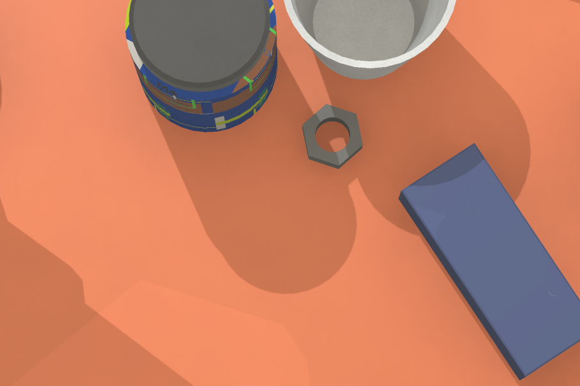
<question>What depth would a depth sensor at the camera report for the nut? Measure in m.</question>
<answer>1.297</answer>
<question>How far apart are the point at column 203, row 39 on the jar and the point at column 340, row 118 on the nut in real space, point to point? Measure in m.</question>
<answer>0.131</answer>
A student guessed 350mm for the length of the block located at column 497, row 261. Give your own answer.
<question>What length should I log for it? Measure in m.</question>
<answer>0.101</answer>
